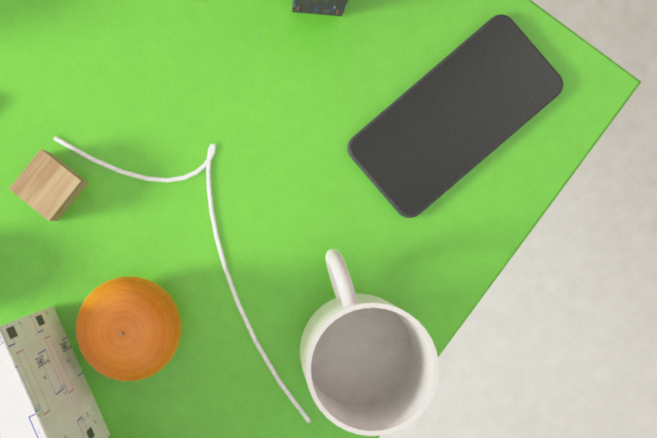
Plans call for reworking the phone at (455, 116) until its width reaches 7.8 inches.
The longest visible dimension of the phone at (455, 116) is 6 inches.
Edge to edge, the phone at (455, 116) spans 2.9 inches.
